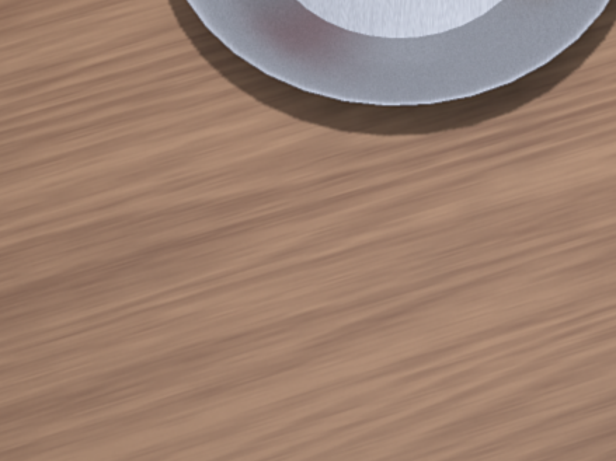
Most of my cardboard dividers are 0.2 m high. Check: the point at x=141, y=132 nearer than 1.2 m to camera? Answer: no
